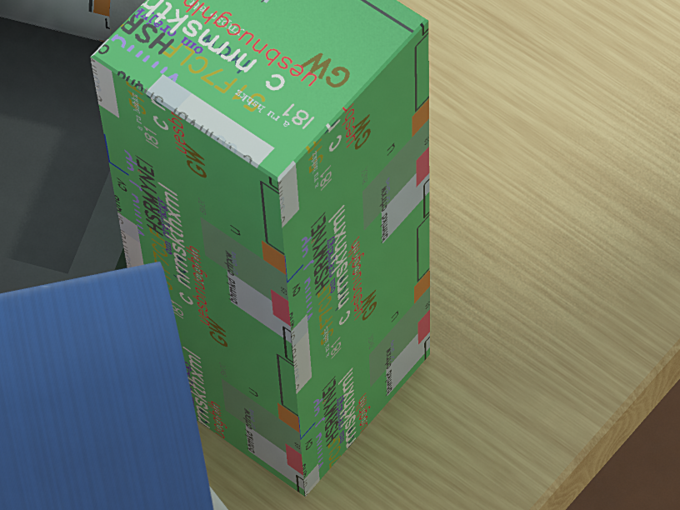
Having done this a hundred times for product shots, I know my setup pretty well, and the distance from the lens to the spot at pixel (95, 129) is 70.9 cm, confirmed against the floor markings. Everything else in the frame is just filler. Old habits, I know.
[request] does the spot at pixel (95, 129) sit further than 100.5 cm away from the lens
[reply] no
